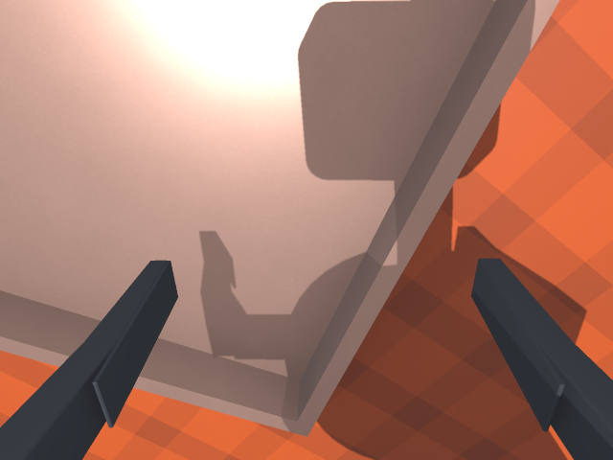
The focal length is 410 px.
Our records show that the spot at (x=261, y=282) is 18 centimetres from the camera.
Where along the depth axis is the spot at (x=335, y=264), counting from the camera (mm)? Approx. 175 millimetres.
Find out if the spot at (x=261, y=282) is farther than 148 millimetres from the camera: Yes.
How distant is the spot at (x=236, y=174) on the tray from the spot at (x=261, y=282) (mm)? Approx. 50 millimetres.
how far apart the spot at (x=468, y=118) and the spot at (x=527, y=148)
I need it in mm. Approx. 46 millimetres.
